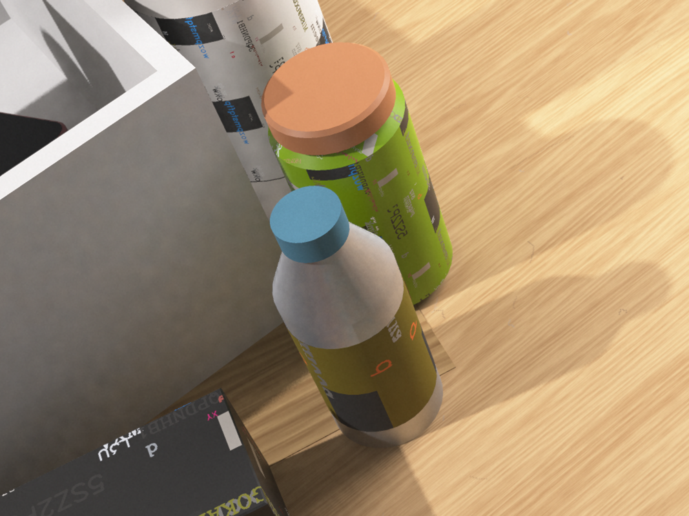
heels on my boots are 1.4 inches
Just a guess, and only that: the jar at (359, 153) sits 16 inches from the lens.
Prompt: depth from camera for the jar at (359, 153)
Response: I'd say 22.4 inches.

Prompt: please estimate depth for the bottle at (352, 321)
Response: Depth: 21.1 inches.

